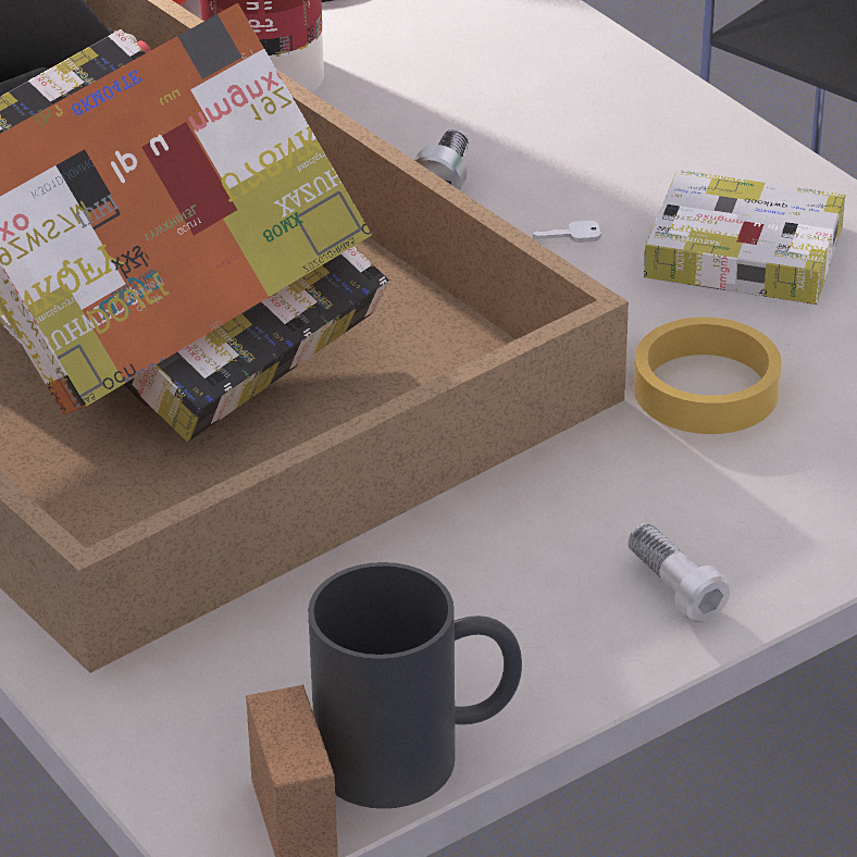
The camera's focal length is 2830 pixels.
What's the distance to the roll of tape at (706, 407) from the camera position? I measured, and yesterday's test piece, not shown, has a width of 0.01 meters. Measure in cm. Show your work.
Actual size ~ 9.1 cm
Endpoints: (634, 375), (780, 375)
Apparent size = 780 - 634 = 146 px
Depth = focal length * actual size / apparent size = 2830 * 9.1 / 146 = 176.4 cm
